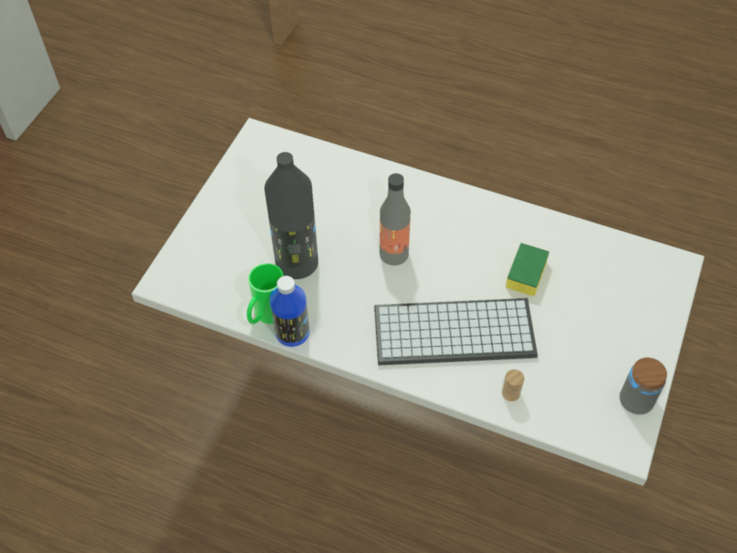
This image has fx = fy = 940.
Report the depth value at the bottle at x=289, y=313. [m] 1.7 m.
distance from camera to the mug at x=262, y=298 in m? 1.75 m.
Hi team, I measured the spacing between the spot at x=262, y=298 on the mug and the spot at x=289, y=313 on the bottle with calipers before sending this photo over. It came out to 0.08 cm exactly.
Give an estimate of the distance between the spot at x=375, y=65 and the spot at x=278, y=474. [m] 1.54 m.
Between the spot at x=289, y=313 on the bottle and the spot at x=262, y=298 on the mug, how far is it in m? 0.08 cm can't be right. It looks like about 0.08 m.
